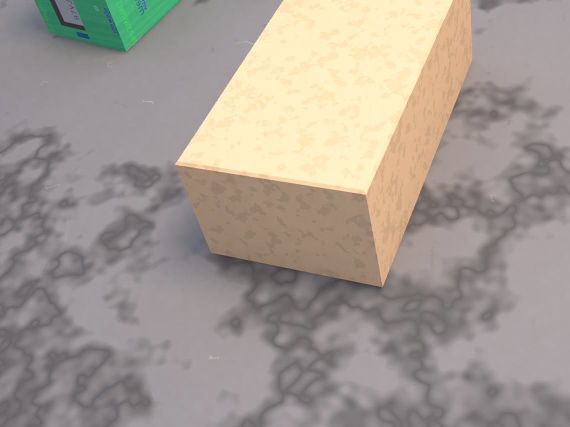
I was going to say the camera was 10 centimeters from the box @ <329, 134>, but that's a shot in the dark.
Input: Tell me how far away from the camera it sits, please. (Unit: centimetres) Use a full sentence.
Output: The box @ <329, 134> is at a depth of 23 centimeters.
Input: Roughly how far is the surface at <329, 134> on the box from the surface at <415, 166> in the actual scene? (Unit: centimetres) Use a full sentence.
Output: Going straight from the surface at <329, 134> on the box to the surface at <415, 166> covers 4 centimeters.
